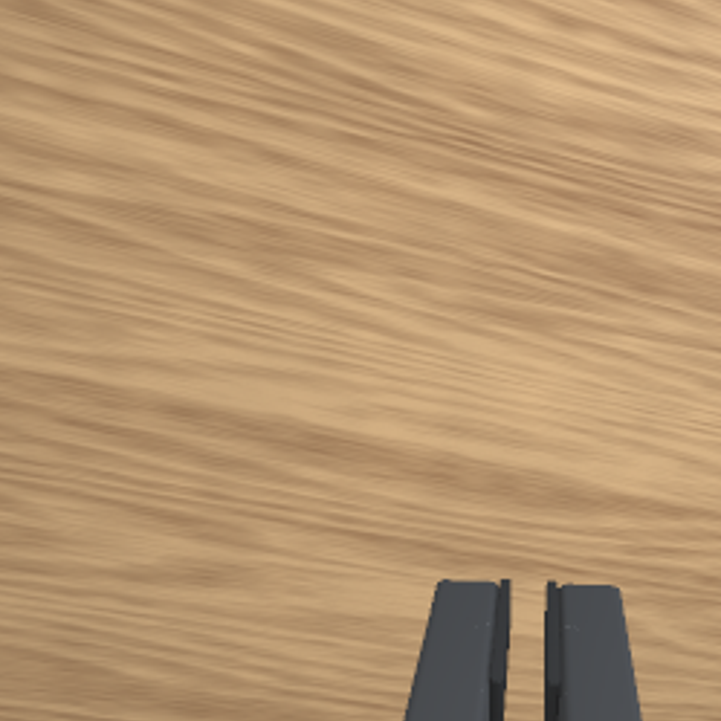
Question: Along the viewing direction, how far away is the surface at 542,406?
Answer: About 14.3 inches.

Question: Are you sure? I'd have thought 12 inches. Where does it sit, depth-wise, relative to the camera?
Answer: About 14.3 inches.

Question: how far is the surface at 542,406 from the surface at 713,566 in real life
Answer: About 6.4 inches.

